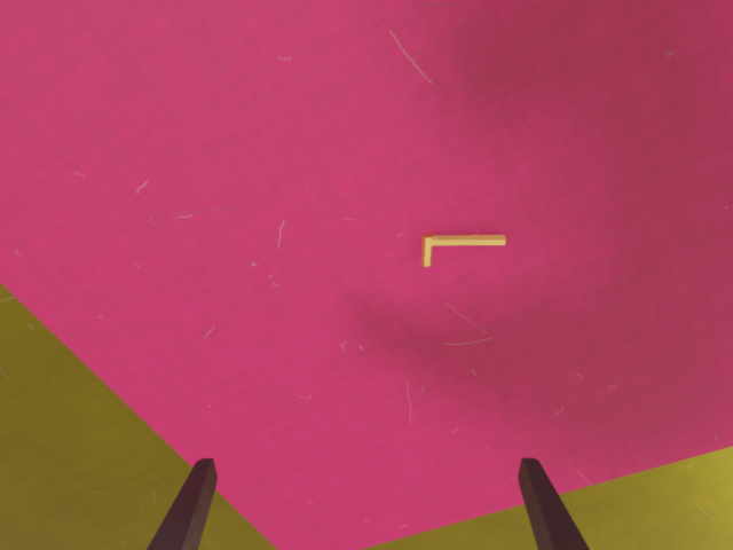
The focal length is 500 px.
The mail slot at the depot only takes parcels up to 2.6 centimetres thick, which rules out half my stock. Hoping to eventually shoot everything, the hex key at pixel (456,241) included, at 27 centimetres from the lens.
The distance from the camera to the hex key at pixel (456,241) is 20.2 centimetres.
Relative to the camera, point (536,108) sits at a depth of 17.8 centimetres.
